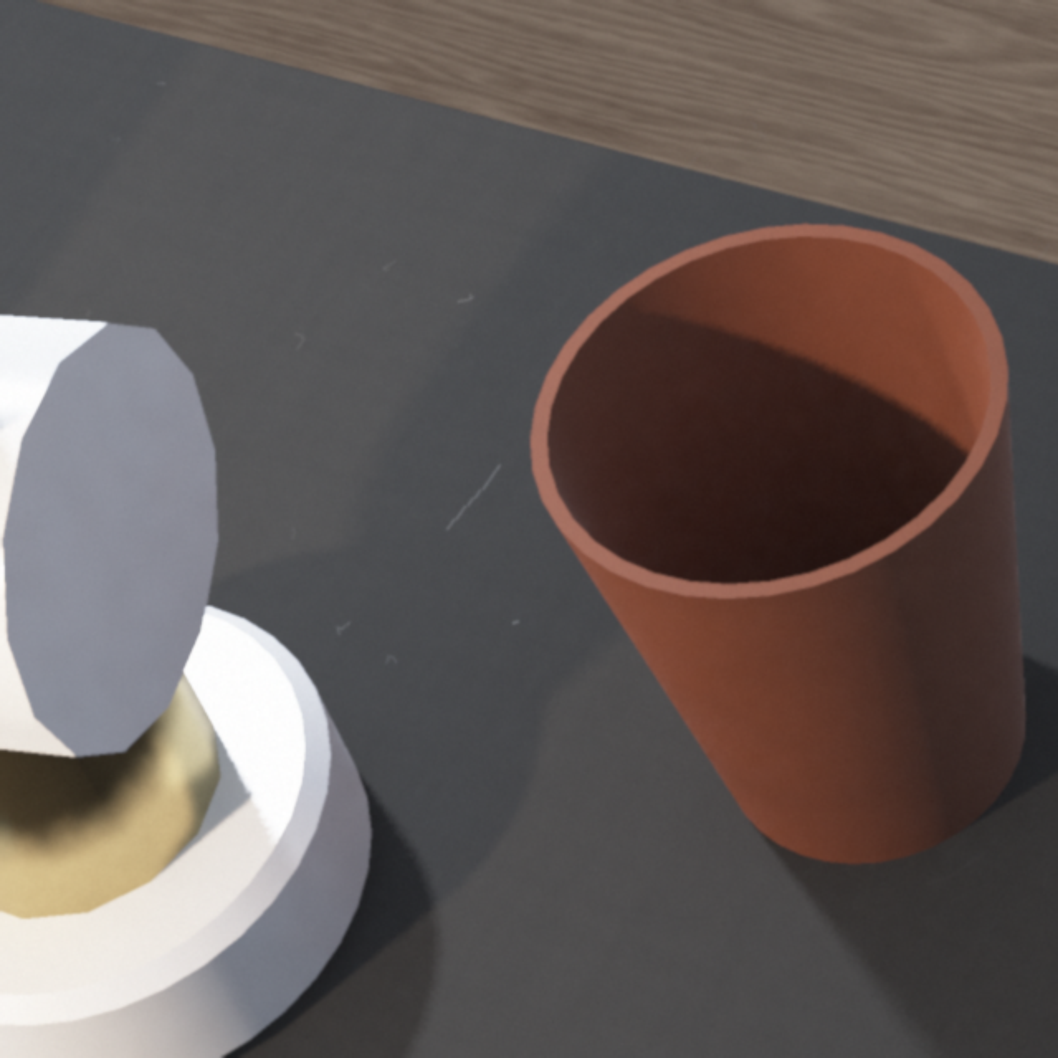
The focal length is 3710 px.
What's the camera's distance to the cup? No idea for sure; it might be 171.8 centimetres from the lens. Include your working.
True span ≈ 8.0 cm
Edges: (579, 557), (1015, 534)
Apparent span = √((1015 - 579)² + (557 - 534)²) = 437 px
Distance from the camera = focal length × true span / apparent span = 3710 × 8.0 / 437 = 67.9 cm
